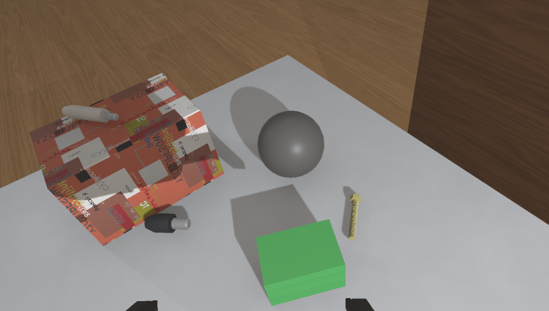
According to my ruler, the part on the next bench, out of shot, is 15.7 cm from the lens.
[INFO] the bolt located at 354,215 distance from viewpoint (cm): 26.6
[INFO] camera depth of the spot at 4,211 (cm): 33.5
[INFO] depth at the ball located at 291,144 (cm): 27.1
